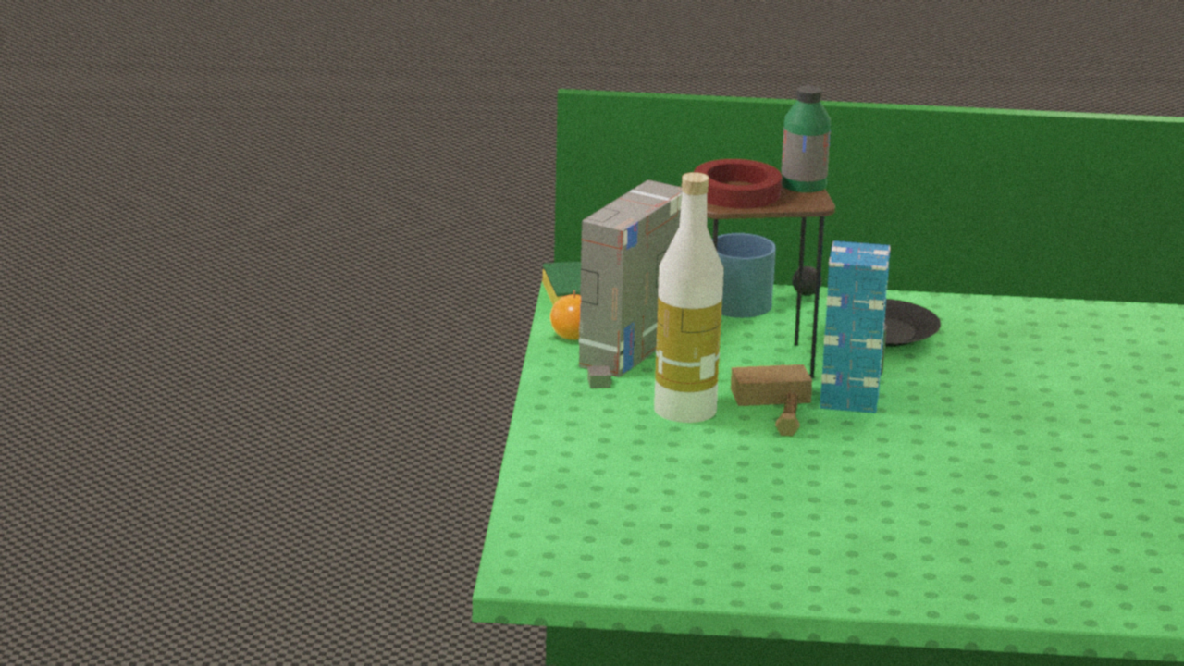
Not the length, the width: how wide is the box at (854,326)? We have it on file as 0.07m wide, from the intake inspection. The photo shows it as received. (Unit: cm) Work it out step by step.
Actual size ≈ 7.0 cm (your figure)
So the width is 7.0 cm.
